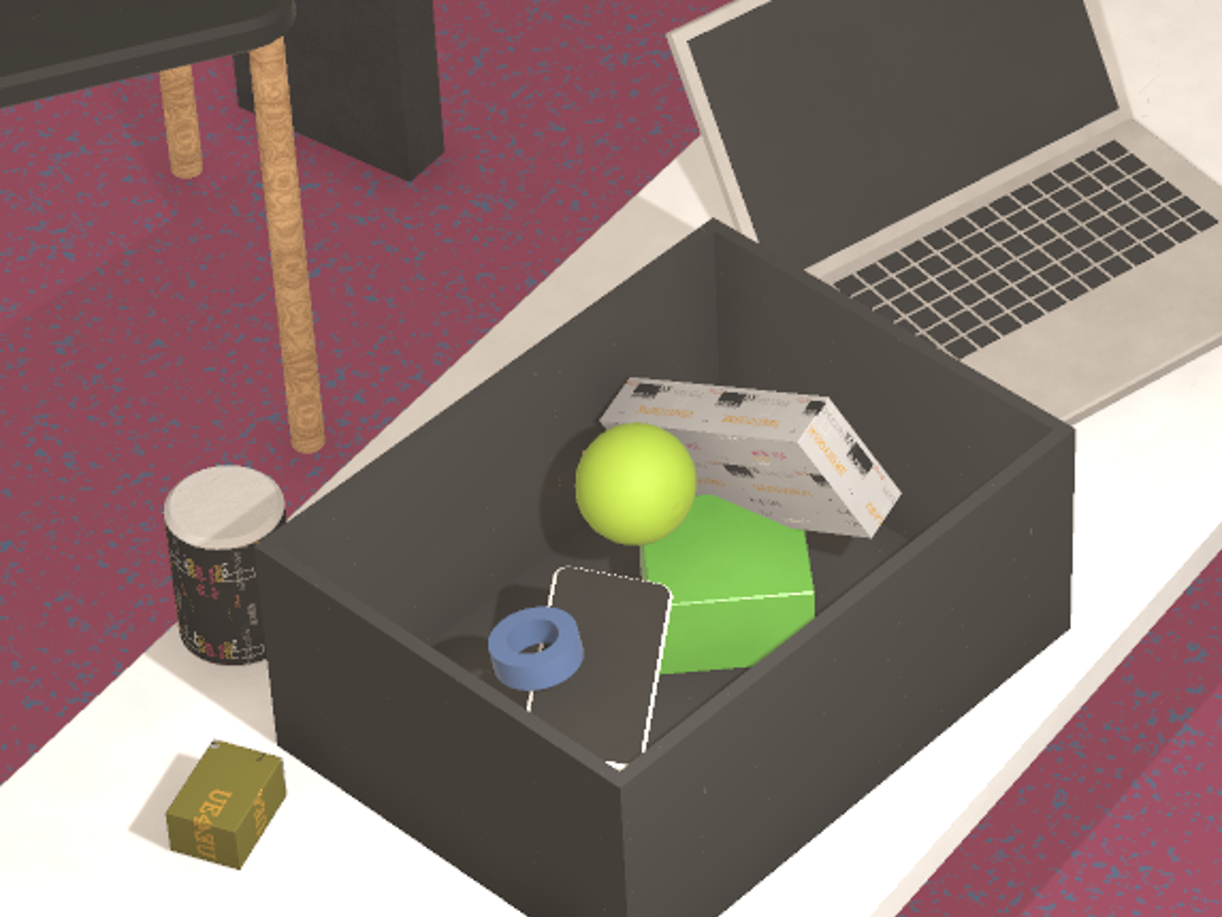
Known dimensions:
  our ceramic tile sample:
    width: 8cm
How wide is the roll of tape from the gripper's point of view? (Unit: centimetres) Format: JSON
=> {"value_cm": 5}
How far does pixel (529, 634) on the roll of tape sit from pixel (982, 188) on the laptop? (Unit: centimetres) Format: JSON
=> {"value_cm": 58}
